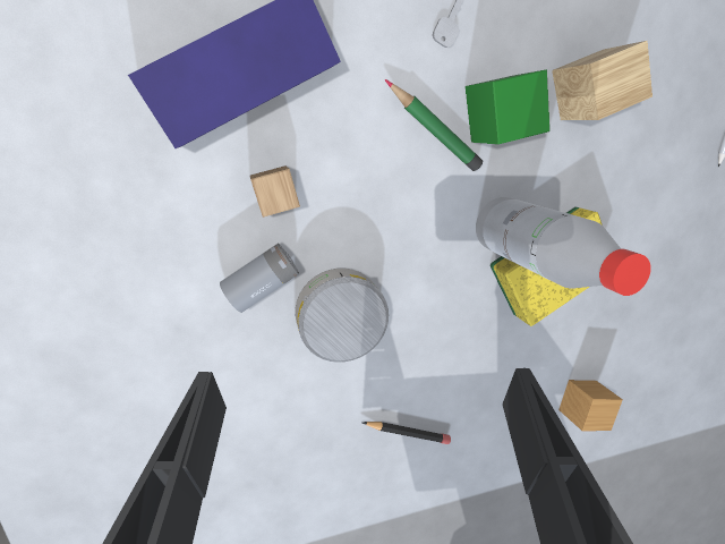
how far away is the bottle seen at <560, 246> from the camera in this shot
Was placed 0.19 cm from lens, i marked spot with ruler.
About 33.8 cm, going by the photo. Is 0.19 cm a typo?
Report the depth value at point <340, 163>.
39.9 cm
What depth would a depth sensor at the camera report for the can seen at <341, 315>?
40.6 cm
